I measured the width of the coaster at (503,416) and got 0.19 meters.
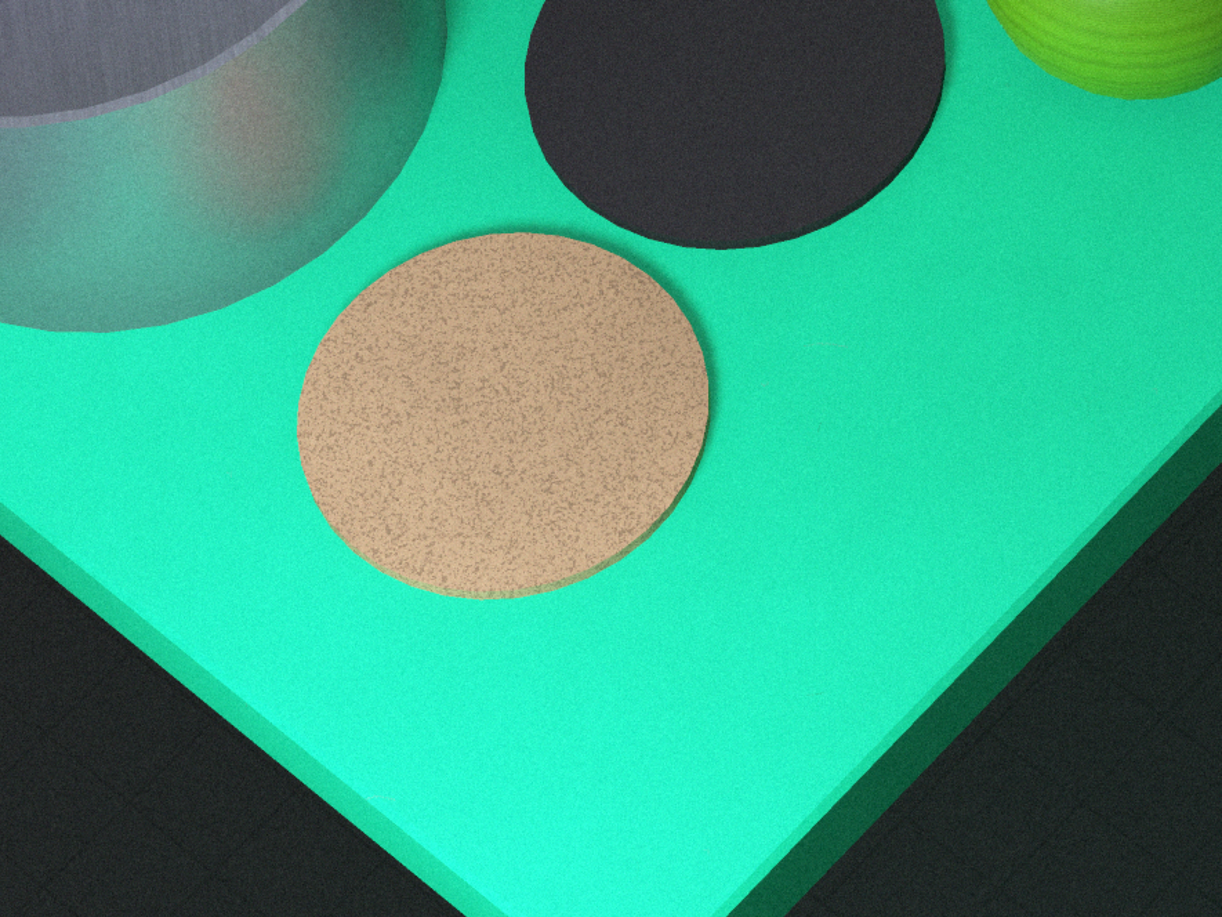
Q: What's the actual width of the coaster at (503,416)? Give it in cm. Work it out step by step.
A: Physical size = 19.0 cm (from the question)
There's nothing to calculate: the width is 19.0 cm.
